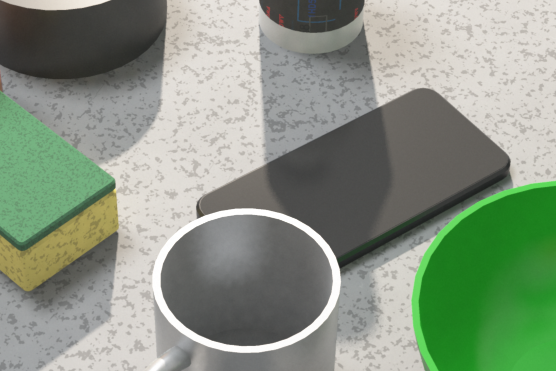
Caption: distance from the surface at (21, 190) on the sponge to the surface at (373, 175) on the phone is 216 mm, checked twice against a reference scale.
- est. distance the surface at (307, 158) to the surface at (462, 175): 96 mm
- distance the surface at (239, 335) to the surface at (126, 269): 86 mm
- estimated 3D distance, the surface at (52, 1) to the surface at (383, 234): 261 mm
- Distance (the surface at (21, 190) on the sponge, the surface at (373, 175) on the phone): 216 mm
